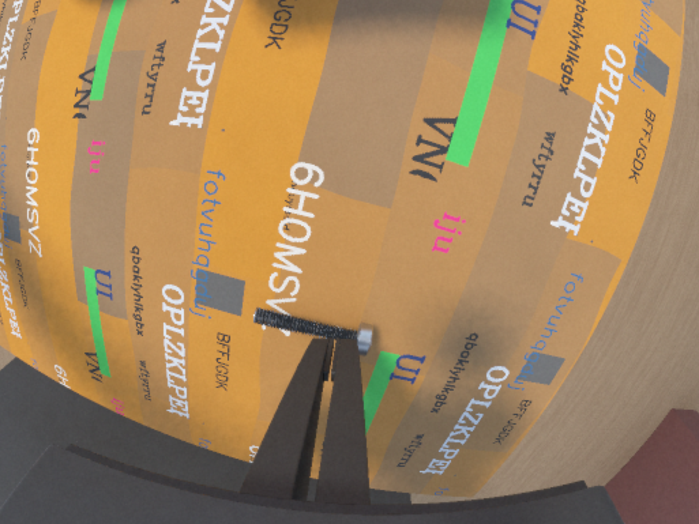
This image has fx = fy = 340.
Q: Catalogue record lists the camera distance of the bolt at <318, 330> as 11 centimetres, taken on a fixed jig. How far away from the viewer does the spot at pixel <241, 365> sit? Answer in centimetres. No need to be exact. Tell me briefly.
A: It's 13 centimetres away.
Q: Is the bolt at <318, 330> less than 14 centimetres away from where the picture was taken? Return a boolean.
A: True
